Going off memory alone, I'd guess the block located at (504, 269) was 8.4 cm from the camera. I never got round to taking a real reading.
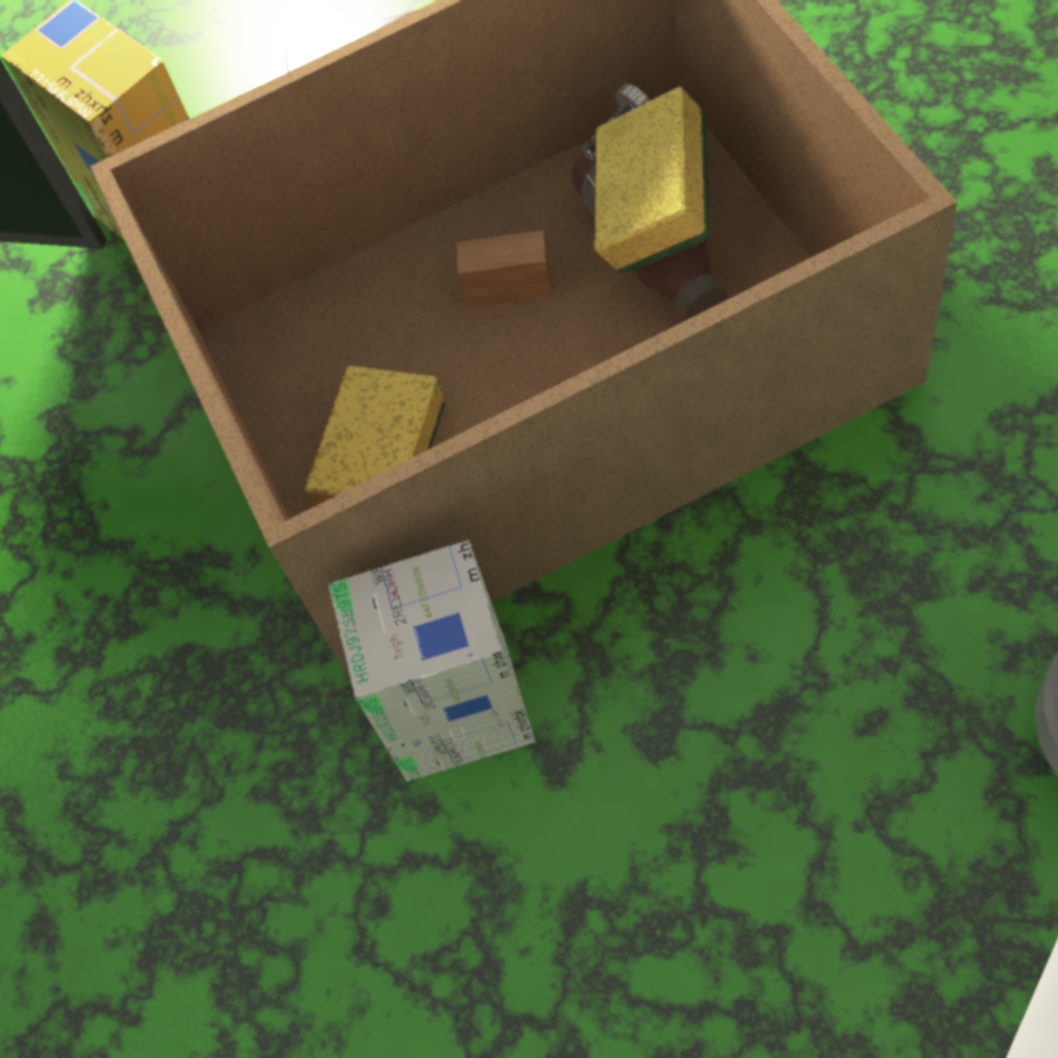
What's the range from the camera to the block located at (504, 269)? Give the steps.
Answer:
True span ~ 5.8 cm
Edge pixels: (459, 275), (548, 263)
Span in the image = sqrt((548 - 459)**2 + (275 - 263)**2) = 90 px
Focal length ~ 1520 px
Depth = focal length * true span / span in the image = 1520 * 5.8 / 90 = 98.0 cm
